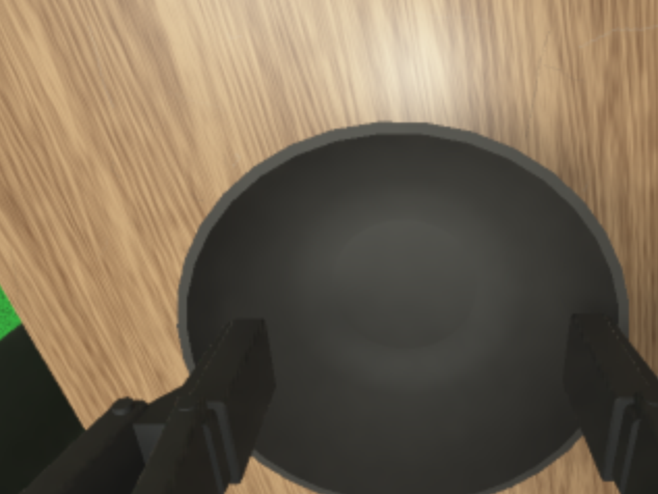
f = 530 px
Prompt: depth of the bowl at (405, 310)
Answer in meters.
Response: ~0.2 m

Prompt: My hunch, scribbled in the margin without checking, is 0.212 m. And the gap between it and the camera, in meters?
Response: ~0.2 m

